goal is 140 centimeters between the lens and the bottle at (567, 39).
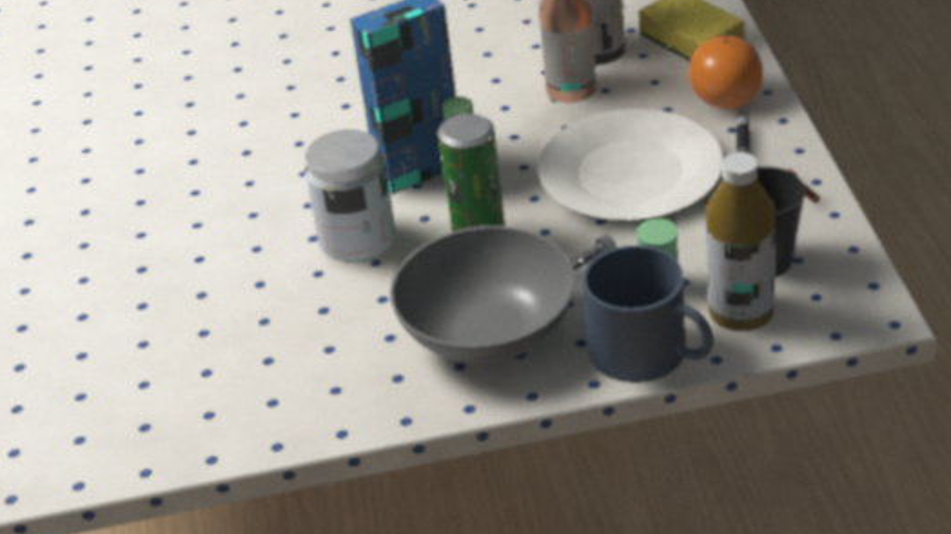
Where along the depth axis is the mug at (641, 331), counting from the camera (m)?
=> 1.52 meters.
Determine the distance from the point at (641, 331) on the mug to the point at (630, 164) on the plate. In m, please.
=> 0.32 meters.
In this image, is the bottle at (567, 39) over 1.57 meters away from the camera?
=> Yes.
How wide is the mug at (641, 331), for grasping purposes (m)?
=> 0.1 meters.
